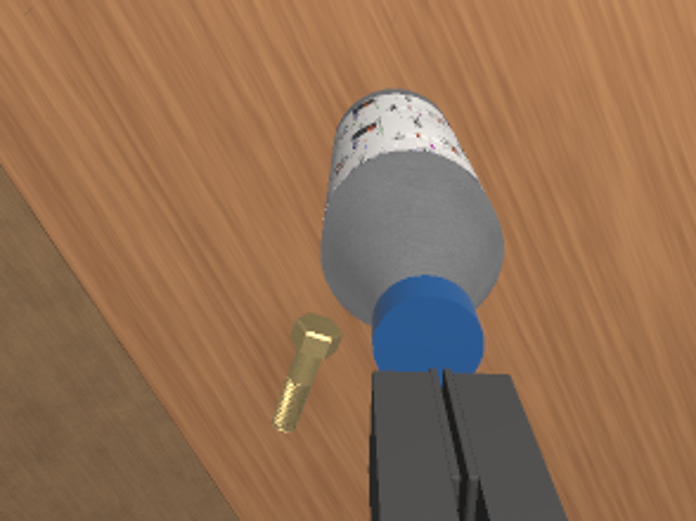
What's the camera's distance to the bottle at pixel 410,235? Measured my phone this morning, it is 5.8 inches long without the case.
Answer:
Its depth is about 8.4 inches.
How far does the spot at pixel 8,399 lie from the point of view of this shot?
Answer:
Around 49.6 inches.
